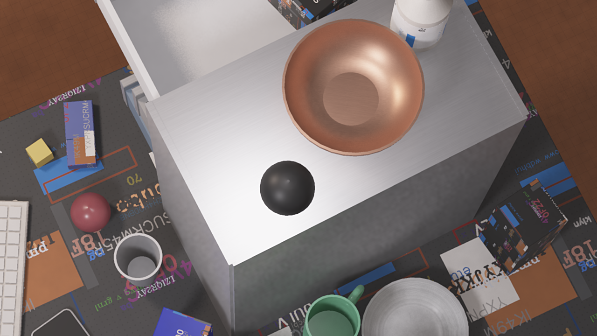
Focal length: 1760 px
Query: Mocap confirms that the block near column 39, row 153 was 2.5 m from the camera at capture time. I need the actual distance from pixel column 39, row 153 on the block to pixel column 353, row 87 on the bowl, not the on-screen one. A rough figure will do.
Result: roughly 0.6 m
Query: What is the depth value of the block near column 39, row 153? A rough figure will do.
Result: 2.5 m
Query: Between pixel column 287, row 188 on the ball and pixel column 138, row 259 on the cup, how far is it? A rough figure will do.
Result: roughly 0.6 m
